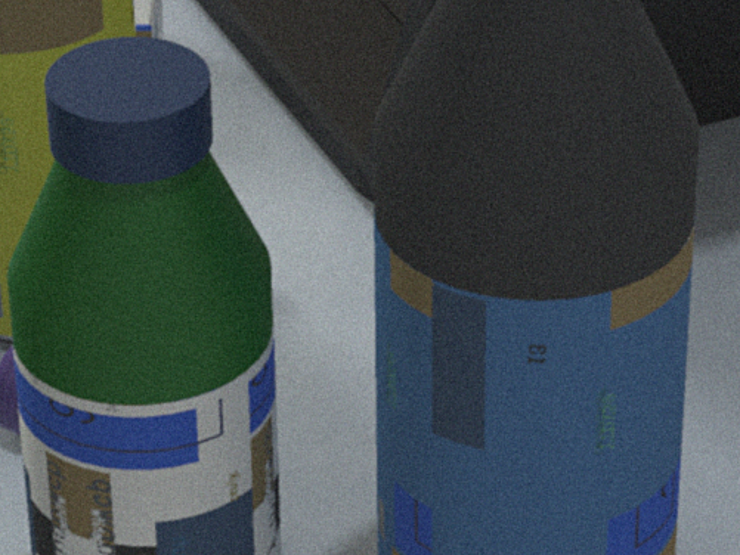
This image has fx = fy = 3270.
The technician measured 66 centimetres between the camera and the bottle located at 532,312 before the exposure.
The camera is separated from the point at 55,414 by 69.1 centimetres.
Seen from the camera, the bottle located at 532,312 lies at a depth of 66 centimetres.
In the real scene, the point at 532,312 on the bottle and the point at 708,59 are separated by 26.9 centimetres, point to point.
